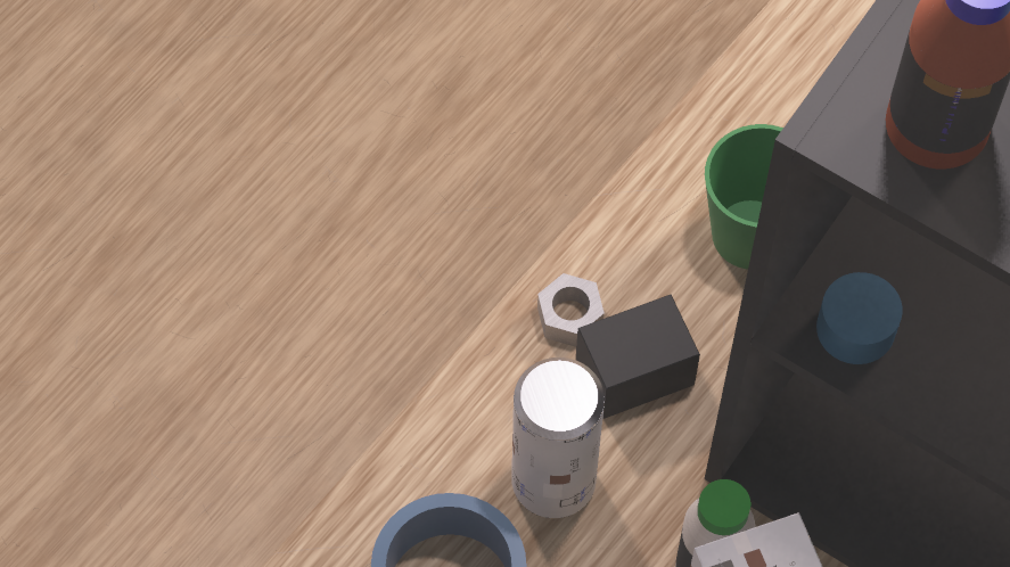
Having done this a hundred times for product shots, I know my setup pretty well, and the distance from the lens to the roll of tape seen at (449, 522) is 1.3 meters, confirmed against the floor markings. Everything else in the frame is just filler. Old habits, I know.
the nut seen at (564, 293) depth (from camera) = 1.4 meters.
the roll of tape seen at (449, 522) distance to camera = 1.3 meters.
